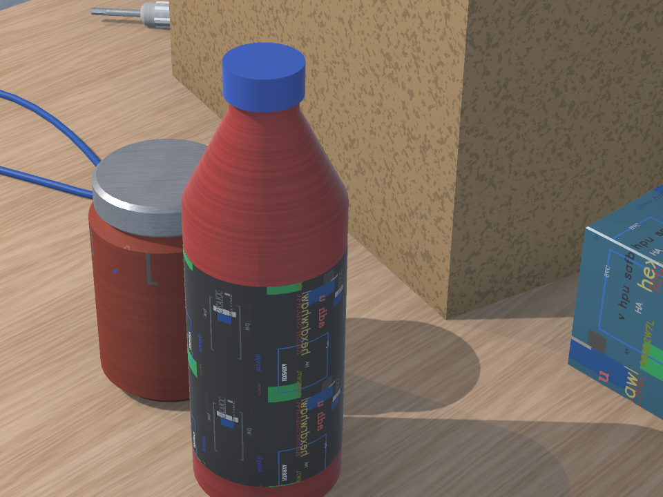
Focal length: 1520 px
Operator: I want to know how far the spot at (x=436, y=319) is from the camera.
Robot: 73.8 cm
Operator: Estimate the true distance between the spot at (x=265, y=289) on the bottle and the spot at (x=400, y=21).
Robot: 19 cm
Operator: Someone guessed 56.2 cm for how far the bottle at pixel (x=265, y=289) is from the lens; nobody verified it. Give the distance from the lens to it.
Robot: 56.1 cm
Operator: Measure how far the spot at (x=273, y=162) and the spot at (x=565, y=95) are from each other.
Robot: 20.9 cm
